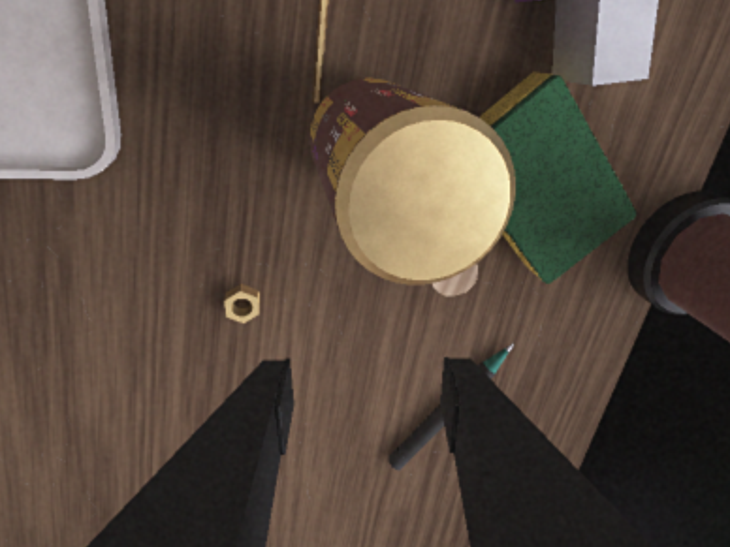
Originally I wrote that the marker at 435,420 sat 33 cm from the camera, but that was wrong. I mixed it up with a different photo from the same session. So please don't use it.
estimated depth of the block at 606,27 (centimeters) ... 22.9
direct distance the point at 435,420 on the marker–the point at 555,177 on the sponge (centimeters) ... 19.5
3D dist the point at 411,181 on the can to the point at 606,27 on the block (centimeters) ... 15.5
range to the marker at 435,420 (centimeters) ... 36.5
